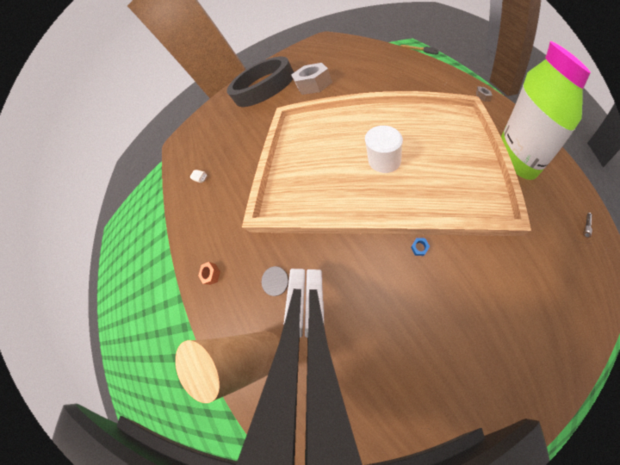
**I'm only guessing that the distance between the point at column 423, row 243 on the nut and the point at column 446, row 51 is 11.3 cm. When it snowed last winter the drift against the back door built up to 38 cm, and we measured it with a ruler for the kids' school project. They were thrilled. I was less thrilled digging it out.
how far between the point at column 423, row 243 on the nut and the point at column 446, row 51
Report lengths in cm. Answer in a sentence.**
The straight-line distance between the point at column 423, row 243 on the nut and the point at column 446, row 51 is 252.4 cm.

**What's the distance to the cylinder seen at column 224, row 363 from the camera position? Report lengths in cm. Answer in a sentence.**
The depth at the cylinder seen at column 224, row 363 is 6.8 cm.

